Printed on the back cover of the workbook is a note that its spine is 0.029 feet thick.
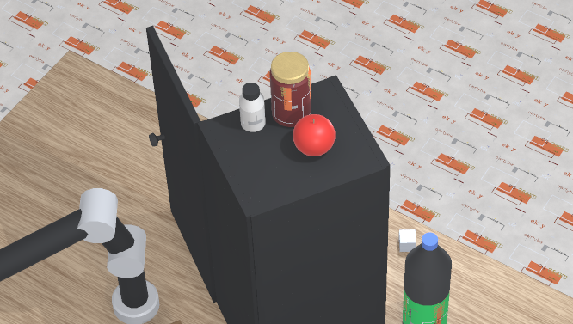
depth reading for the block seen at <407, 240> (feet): 11.4
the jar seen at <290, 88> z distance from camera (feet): 9.5
